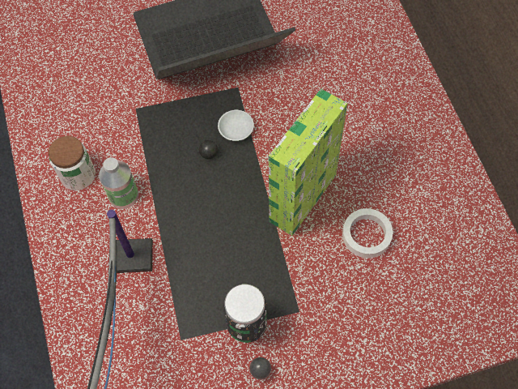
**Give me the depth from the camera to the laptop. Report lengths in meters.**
The camera is 1.82 metres from the laptop.

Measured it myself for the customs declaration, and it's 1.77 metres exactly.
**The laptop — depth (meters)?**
The answer is 1.77 metres.

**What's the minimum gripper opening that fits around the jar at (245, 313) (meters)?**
0.08 metres

